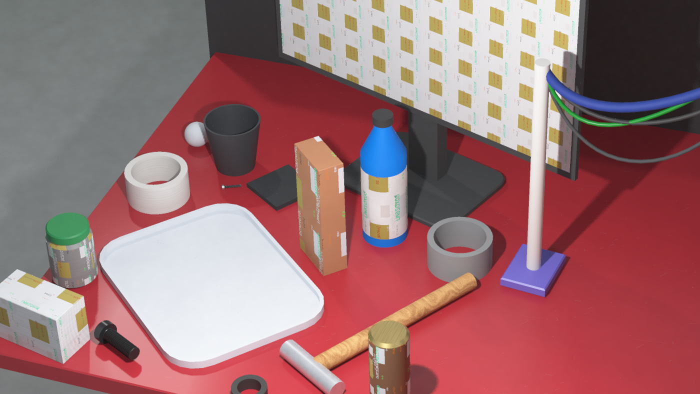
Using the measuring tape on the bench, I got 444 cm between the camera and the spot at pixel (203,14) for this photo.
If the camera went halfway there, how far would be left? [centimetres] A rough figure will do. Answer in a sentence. Going by the figure you gave, it's 222 cm.
